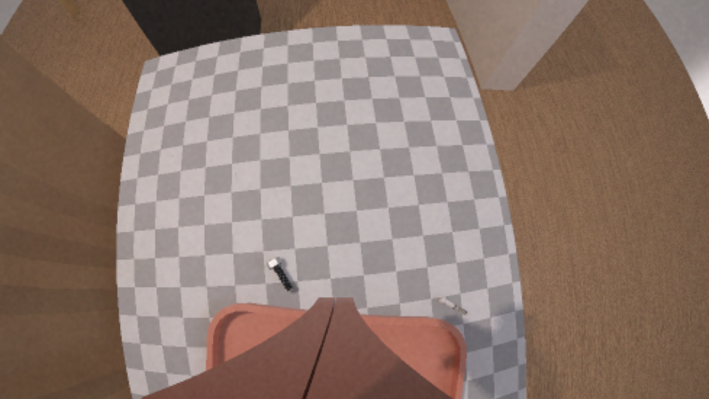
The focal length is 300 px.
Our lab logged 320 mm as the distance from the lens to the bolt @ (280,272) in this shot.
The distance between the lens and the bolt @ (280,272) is 320 mm.
